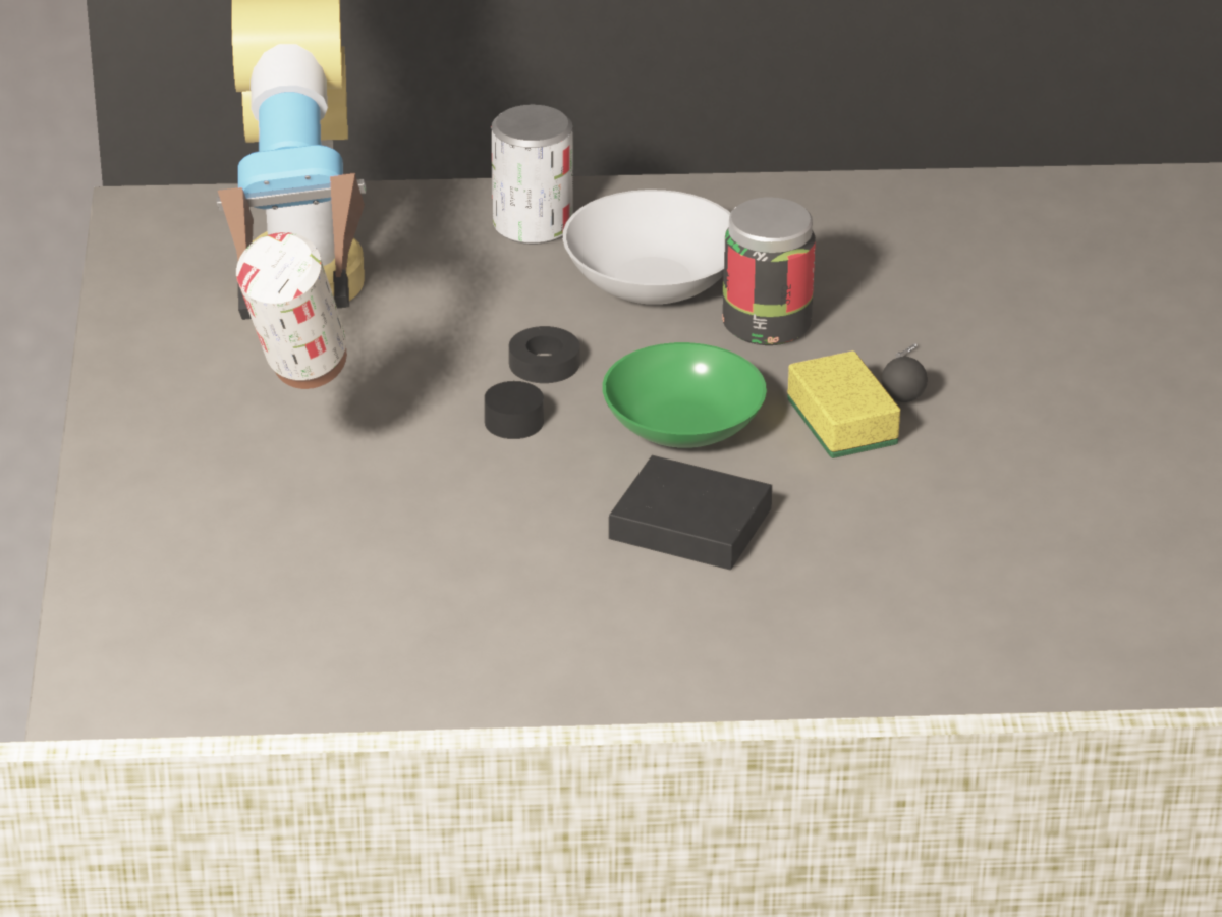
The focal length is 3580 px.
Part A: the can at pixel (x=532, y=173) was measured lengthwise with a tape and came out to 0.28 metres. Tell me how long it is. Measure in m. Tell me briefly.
0.28 metres.

